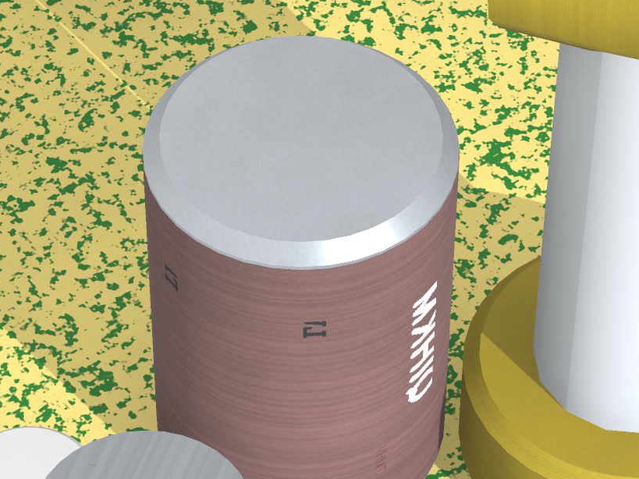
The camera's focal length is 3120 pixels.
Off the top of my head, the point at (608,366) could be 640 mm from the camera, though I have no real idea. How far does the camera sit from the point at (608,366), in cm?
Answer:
74.6cm
